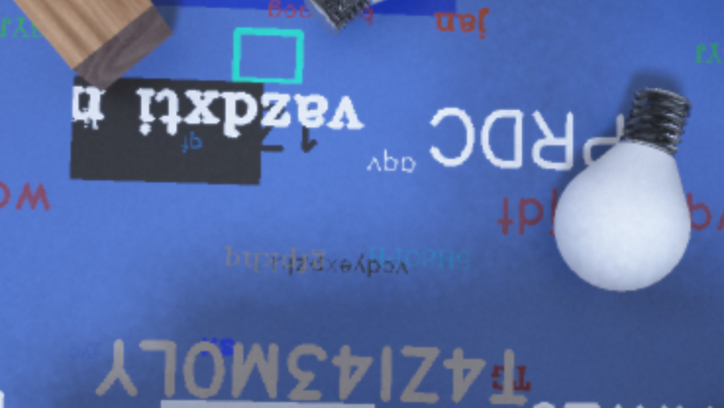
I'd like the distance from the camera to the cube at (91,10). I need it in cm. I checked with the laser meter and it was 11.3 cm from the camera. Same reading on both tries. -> 11.3
